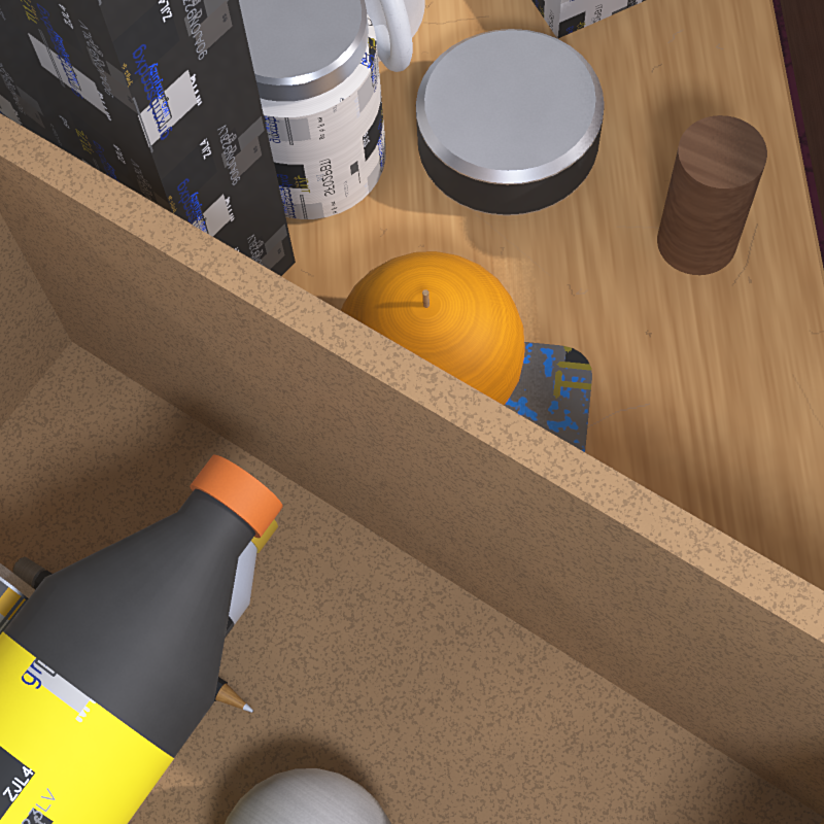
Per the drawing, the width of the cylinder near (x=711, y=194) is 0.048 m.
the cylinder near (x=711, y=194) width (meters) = 0.048
